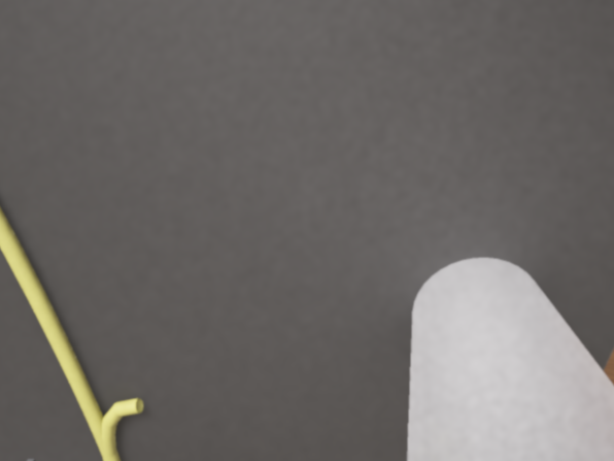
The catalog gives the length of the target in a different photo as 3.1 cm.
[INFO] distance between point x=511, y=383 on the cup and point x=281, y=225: 9 cm
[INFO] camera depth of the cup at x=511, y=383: 11.9 cm
